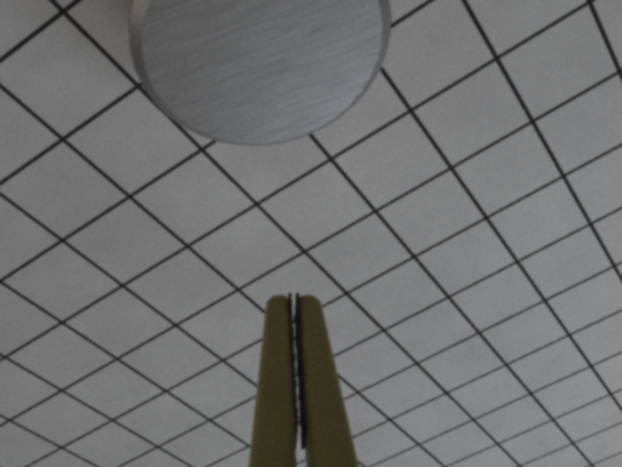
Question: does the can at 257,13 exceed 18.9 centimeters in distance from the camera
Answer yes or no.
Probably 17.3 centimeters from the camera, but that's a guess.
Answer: Yes

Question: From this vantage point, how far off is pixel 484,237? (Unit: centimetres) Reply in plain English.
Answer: The camera sees pixel 484,237 at a depth of 36.2 centimeters.

